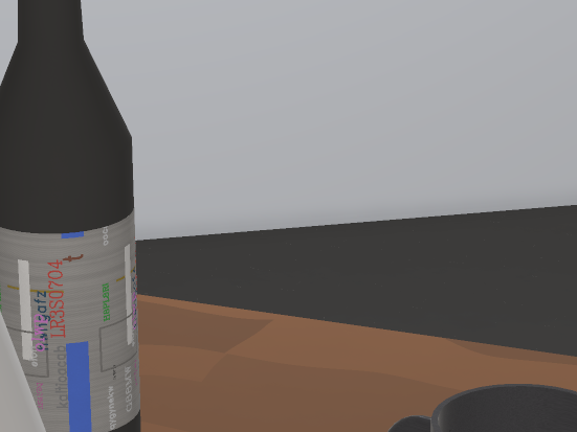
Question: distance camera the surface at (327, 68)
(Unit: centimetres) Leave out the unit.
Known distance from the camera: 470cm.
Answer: 470

